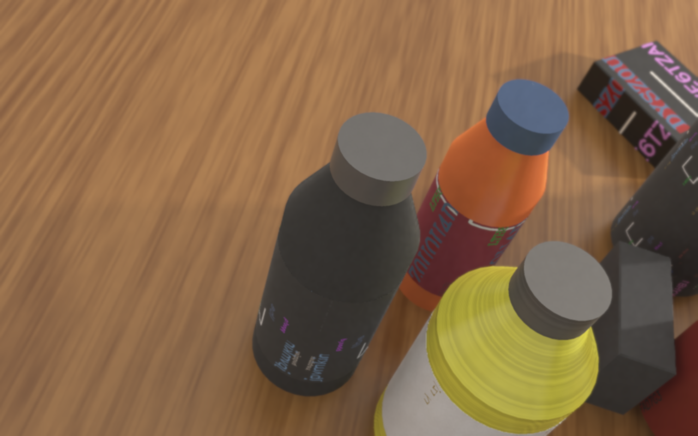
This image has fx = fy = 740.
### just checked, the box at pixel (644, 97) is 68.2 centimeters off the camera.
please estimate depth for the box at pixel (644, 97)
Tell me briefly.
The camera is 68.2 centimeters from the box at pixel (644, 97).

